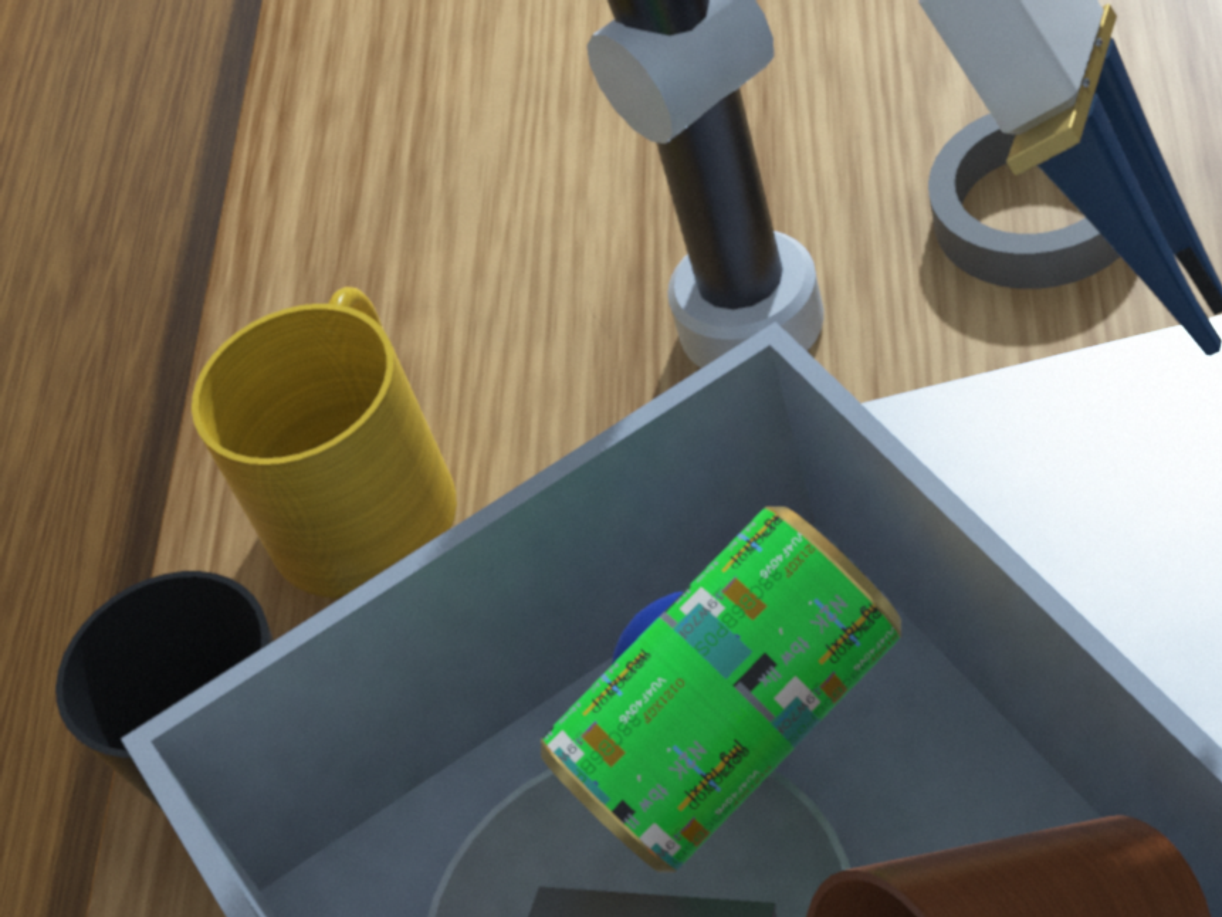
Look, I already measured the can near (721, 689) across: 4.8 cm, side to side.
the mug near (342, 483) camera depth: 70.6 cm.
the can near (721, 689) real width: 4.8 cm.
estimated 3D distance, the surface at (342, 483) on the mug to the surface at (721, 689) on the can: 19.7 cm.
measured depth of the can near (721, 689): 55.7 cm.
